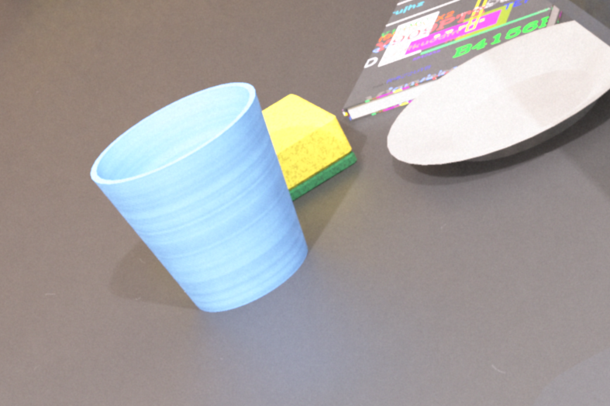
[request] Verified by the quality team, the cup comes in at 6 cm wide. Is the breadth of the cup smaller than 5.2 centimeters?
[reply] Nope
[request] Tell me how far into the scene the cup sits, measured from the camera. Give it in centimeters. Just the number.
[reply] 65.2
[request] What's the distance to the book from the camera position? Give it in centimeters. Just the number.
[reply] 81.9
